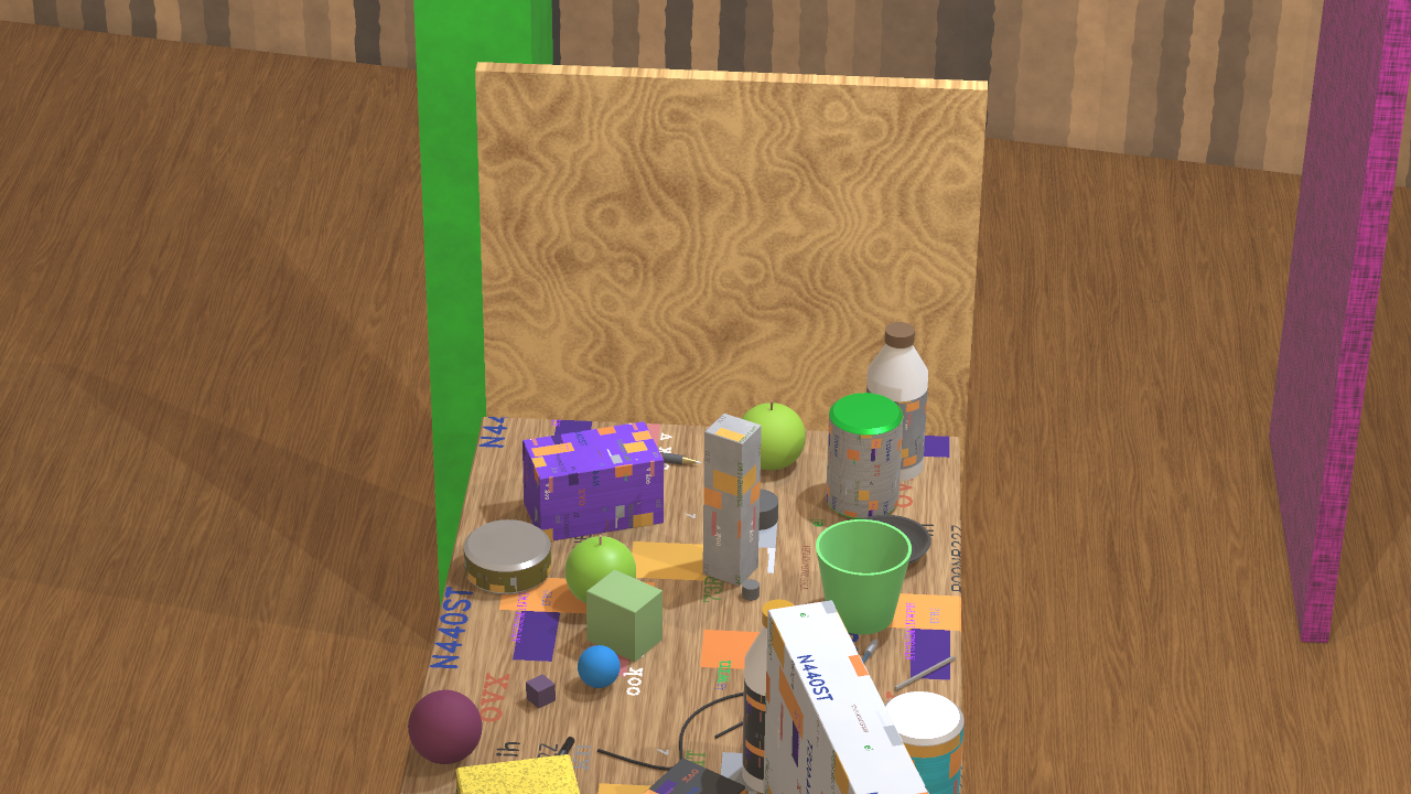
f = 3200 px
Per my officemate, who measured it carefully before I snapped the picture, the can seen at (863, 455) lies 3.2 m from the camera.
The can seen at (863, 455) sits 3.2 m from the camera.
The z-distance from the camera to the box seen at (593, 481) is 3.2 m.
